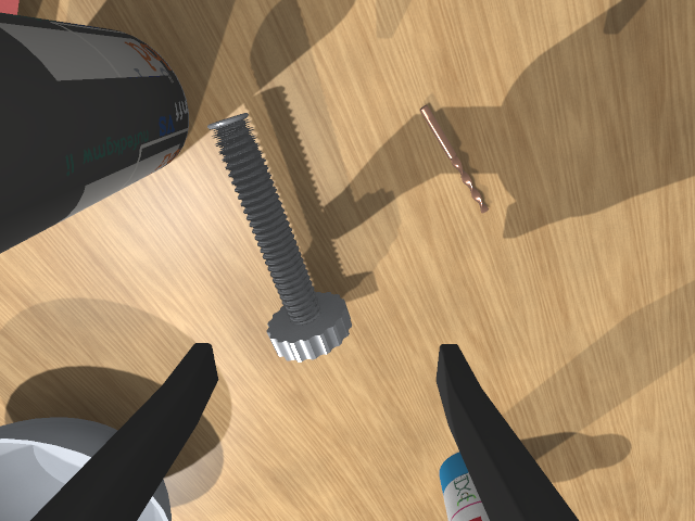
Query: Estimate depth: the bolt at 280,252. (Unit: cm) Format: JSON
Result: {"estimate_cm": 16}
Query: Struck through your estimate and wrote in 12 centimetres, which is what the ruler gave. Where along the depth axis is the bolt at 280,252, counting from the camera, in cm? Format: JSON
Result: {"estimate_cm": 12}
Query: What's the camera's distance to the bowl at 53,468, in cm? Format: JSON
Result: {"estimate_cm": 20}
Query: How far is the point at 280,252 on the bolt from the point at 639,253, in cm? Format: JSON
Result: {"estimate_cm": 13}
